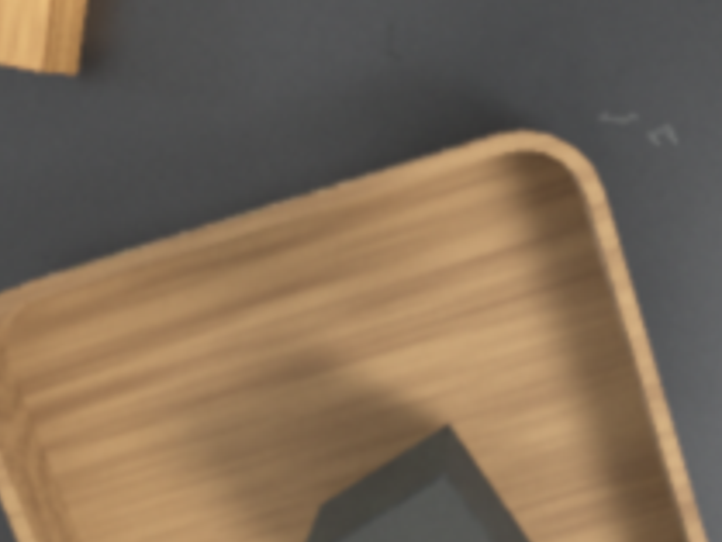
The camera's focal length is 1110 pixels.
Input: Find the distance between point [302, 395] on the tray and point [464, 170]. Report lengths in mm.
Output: roughly 51 mm
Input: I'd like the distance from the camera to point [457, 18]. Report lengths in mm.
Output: roughly 199 mm
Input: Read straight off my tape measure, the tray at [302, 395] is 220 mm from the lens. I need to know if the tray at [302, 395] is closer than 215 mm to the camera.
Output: nope
